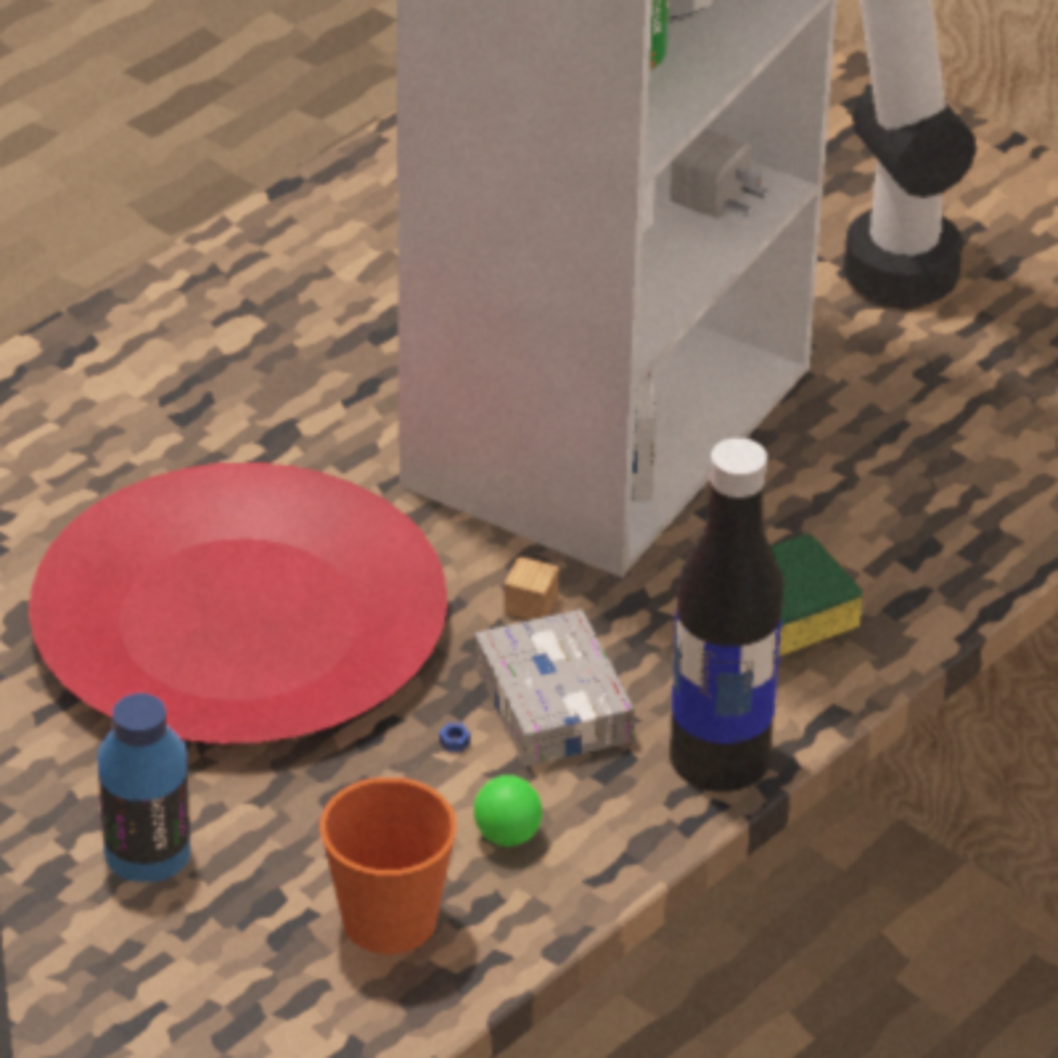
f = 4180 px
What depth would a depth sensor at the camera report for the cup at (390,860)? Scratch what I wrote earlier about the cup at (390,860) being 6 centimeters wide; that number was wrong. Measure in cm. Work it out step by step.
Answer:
Physical size ≈ 6.5 cm
Opposite edges: (329, 866), (448, 866)
Size in the image = 448 - 329 = 119 px
Distance = focal length × physical size / size in the image = 4180 × 6.5 / 119 = 228.3 cm
